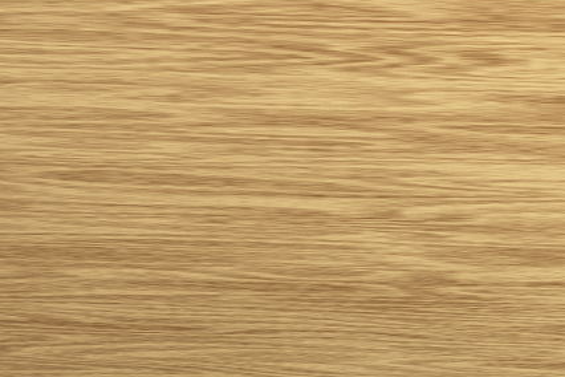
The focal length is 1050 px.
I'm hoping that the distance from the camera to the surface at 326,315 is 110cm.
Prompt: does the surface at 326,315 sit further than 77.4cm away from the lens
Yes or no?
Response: no

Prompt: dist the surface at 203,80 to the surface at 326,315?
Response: about 19cm

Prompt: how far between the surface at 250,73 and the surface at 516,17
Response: about 12.5cm

